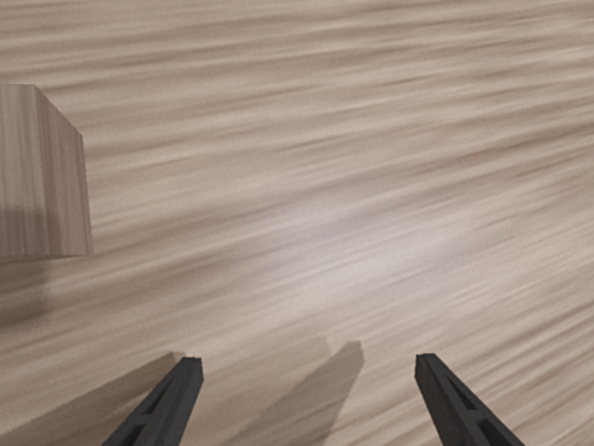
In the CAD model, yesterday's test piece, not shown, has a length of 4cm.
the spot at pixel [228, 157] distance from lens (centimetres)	14
